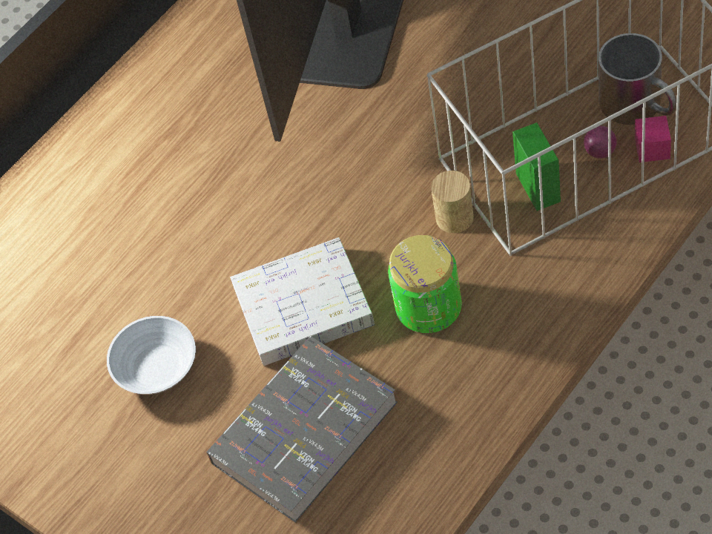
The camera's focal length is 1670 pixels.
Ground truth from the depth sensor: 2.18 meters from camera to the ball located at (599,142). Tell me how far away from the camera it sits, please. The answer is 2.18 meters.
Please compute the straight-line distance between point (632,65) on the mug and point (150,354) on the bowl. It comes to 0.75 meters.
